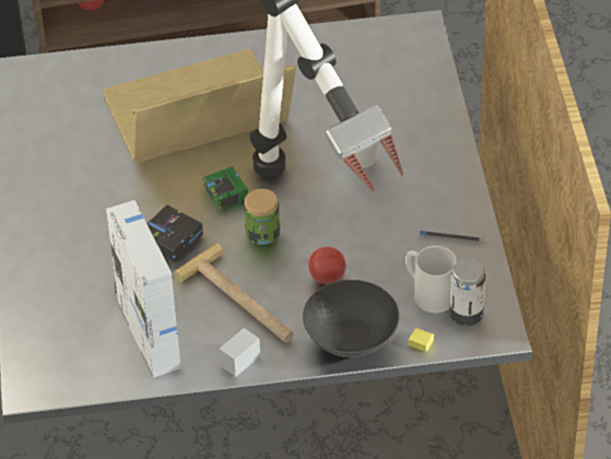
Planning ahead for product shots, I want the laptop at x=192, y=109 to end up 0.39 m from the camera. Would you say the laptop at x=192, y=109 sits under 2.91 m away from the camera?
no

